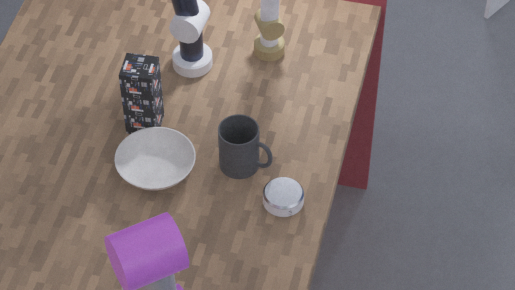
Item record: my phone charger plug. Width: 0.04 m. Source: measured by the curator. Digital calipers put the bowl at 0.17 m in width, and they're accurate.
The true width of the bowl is 0.17 m.
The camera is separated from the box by 2.47 m.
